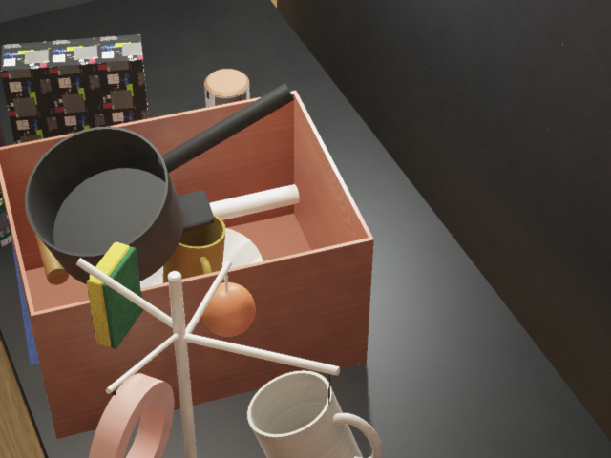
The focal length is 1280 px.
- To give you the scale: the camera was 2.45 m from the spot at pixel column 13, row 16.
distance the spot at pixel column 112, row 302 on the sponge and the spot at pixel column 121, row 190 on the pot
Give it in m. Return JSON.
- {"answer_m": 0.4}
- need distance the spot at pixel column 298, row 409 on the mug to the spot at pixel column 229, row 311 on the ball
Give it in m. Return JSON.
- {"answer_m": 0.14}
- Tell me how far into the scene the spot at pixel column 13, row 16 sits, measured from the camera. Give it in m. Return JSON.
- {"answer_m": 2.45}
